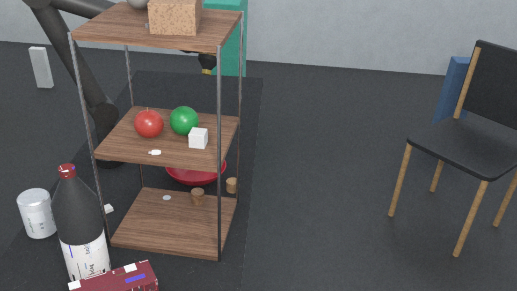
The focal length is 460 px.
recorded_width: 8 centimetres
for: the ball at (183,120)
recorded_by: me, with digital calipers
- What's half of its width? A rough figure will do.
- It works out to 4 centimetres.
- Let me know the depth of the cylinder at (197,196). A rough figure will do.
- It's 159 centimetres away.
